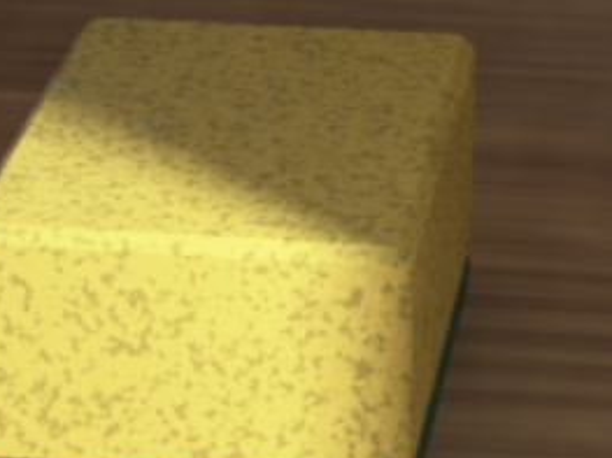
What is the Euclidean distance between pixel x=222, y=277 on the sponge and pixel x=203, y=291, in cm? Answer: 0.3 centimetres
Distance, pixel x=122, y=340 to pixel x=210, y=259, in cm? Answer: 1.7 centimetres
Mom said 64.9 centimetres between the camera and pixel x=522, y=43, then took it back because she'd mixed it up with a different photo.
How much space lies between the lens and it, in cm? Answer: 65.3 centimetres
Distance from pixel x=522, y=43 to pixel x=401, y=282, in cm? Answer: 17 centimetres
